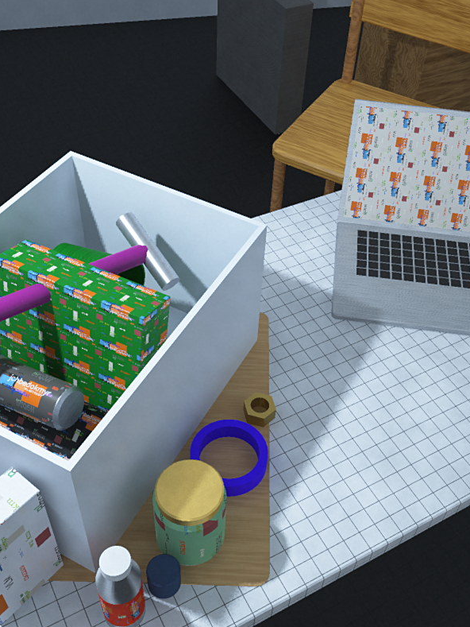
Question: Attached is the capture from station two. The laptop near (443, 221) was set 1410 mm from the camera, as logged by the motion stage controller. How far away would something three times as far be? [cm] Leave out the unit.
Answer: 423

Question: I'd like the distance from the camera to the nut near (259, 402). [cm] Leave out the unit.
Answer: 112.8

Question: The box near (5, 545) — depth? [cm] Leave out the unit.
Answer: 81.4

